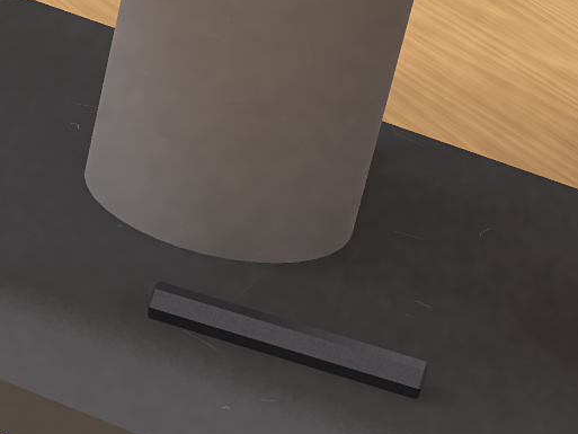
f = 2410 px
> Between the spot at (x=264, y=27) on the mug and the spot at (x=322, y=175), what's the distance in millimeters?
Approximately 44 mm
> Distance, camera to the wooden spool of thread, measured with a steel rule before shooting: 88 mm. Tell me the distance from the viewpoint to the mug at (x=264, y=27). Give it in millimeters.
Approximately 565 mm
